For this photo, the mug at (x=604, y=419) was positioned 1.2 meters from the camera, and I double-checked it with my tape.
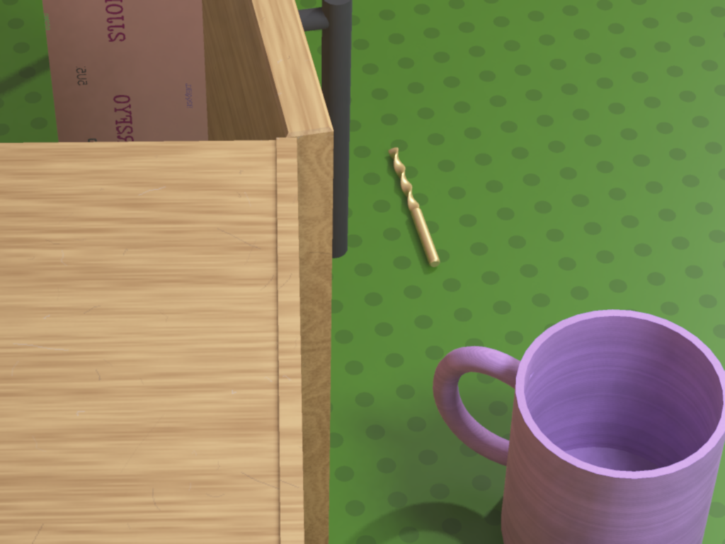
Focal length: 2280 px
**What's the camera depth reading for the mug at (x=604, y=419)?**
1.2 meters

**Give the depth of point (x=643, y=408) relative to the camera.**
1.185 meters

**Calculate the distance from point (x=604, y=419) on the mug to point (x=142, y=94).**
0.312 meters

